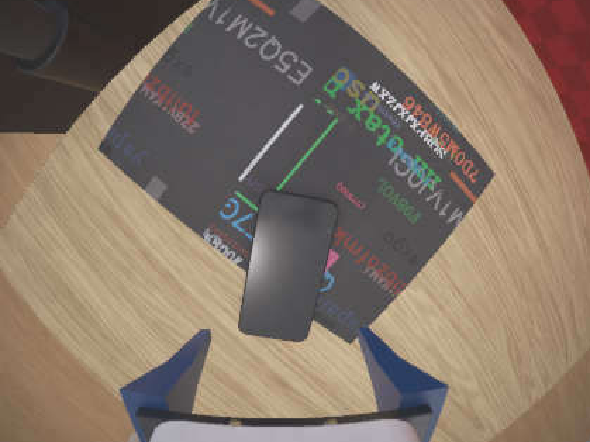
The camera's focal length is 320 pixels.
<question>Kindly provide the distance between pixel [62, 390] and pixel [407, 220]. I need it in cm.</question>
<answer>192.5 cm</answer>
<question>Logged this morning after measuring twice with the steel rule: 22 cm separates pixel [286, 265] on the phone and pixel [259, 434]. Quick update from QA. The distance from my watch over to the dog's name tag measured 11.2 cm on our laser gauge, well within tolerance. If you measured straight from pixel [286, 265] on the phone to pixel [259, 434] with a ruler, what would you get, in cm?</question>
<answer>22 cm</answer>
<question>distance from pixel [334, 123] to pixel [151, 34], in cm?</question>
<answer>61.5 cm</answer>
